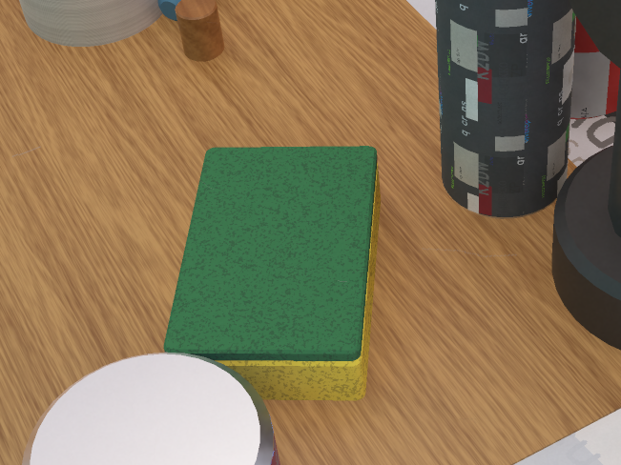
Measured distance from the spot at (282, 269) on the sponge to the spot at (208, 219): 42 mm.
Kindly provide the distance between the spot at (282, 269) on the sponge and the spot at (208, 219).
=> 42 mm.
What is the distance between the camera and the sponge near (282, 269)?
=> 493 mm.
